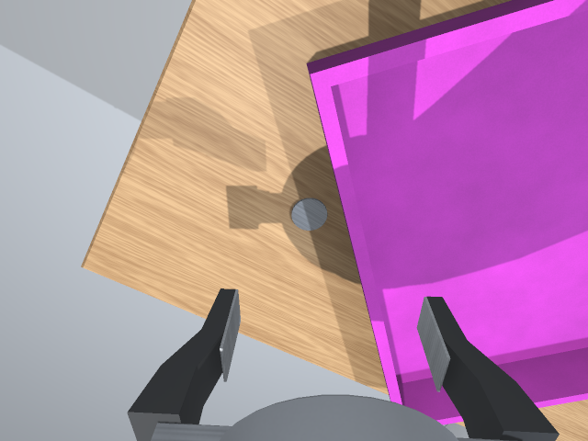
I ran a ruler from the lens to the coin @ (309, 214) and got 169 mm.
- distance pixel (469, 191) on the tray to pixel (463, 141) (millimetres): 24
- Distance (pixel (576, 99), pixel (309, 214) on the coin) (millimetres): 115
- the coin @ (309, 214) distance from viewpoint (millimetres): 169
